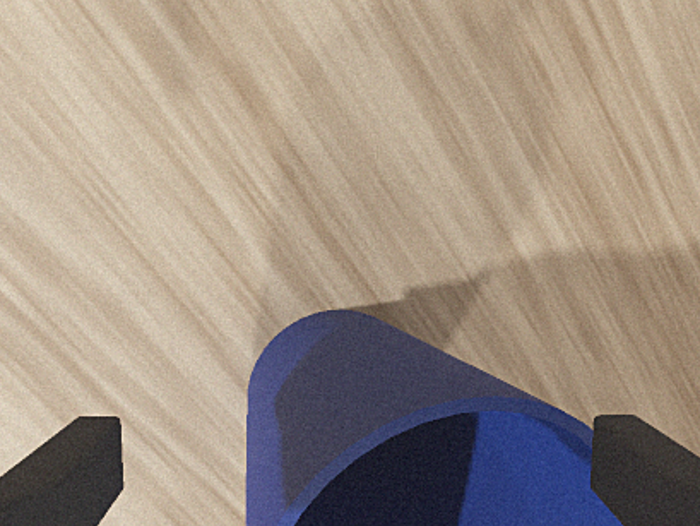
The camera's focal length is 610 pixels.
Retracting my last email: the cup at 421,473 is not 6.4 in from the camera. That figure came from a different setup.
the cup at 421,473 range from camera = 8.1 in
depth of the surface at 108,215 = 7.3 in
